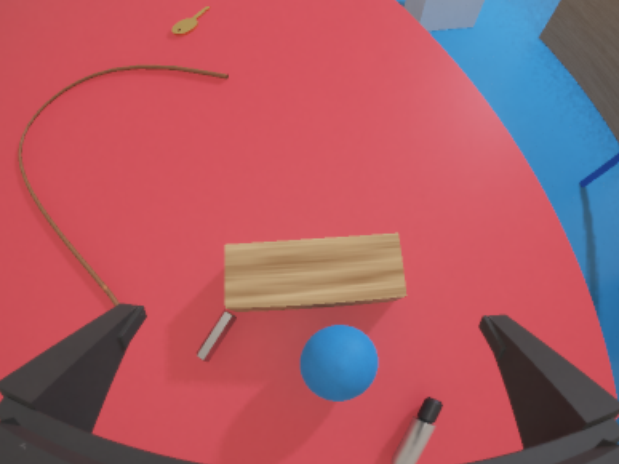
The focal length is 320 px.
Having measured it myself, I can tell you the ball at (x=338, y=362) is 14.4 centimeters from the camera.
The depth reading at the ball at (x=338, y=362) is 14.4 centimeters.
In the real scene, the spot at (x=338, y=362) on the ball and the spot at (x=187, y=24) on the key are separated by 34.4 centimeters, point to point.
